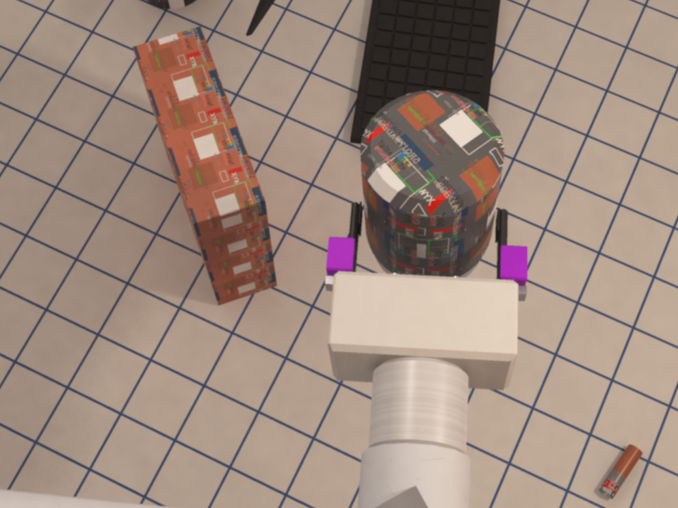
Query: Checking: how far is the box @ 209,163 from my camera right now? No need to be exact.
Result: 0.87 m
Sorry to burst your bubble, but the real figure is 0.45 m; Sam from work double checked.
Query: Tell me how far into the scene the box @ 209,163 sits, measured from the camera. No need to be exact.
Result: 0.45 m
